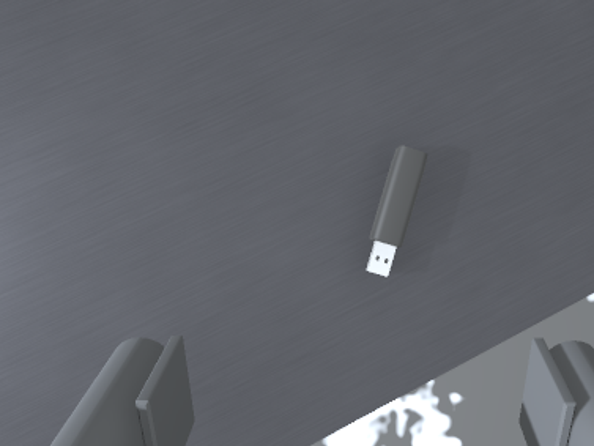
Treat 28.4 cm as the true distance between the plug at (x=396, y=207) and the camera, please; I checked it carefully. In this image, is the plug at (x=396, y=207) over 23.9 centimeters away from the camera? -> Yes.
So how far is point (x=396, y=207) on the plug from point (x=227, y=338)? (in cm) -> 11.1 centimeters.
